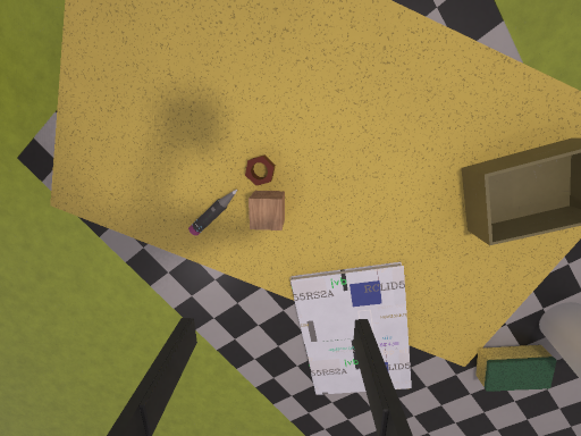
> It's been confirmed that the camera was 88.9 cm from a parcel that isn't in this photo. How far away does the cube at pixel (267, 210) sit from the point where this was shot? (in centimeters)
Relative to the camera, the cube at pixel (267, 210) sits at a depth of 30.6 cm.
